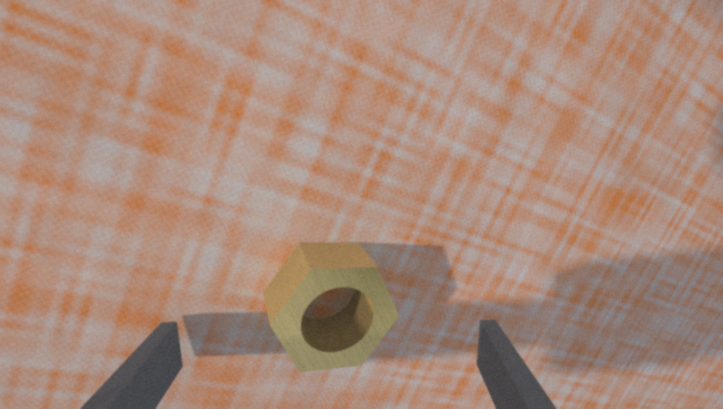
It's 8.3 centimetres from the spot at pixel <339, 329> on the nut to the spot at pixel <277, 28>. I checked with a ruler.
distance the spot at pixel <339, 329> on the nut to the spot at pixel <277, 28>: 8.3 centimetres
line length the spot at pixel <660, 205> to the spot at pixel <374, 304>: 12.4 centimetres
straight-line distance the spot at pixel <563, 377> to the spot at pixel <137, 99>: 18.6 centimetres
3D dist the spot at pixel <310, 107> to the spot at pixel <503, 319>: 10.5 centimetres
